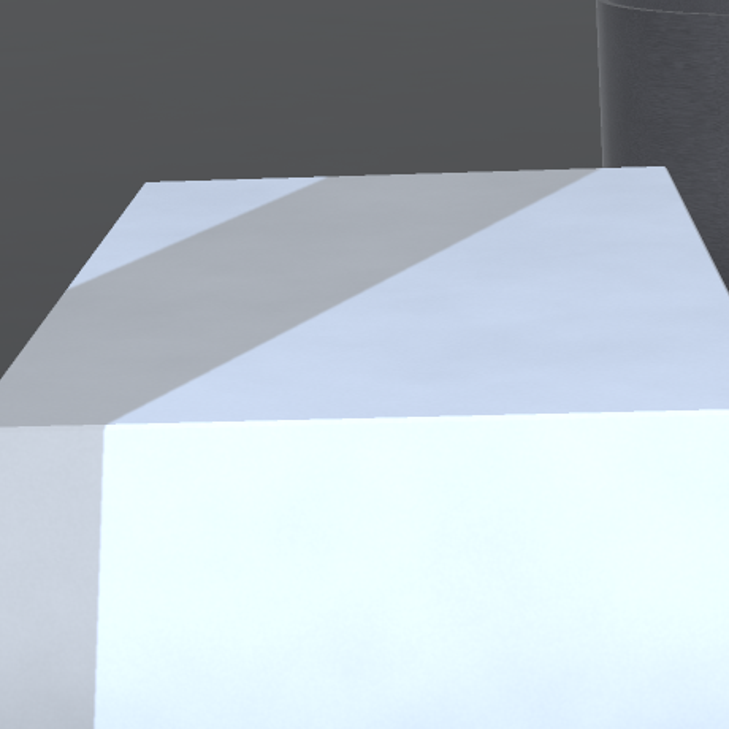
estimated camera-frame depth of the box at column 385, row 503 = 42.8 centimeters
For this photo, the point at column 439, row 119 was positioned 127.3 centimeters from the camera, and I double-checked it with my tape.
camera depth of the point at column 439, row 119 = 127.3 centimeters
